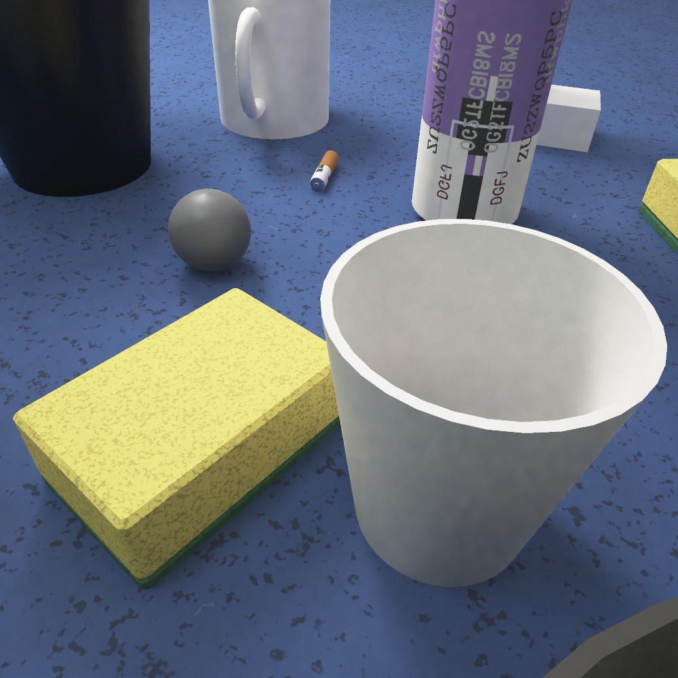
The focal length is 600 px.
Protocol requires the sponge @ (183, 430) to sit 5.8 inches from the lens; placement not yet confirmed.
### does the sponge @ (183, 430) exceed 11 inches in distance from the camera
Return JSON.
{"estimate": false}

